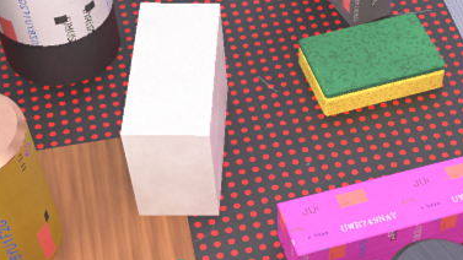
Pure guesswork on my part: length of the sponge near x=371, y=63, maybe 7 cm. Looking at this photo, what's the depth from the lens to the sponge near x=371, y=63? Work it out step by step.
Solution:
Real size ≈ 9.9 cm
Edges: (307, 79), (435, 47)
Size in pixels = √((435 − 307)² + (79 − 47)²) = 132 px
Focal length ≈ 970 px
Distance = focal length × real size ÷ size in pixels = 970 × 9.9 ÷ 132 = 72.8 cm
